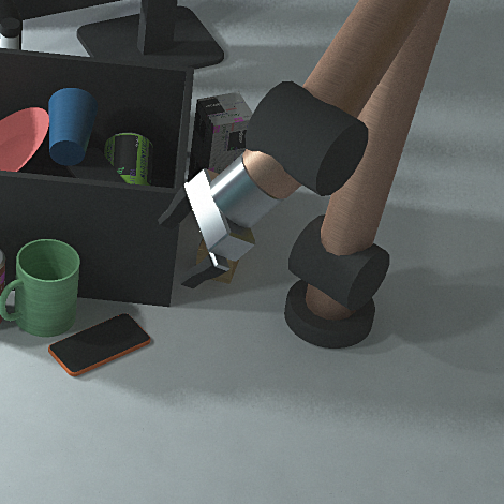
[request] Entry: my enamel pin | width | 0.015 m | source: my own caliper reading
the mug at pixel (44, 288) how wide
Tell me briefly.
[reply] Around 0.1 m, I'd say.
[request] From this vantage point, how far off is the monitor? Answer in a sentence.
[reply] I'd say 3.5 m.
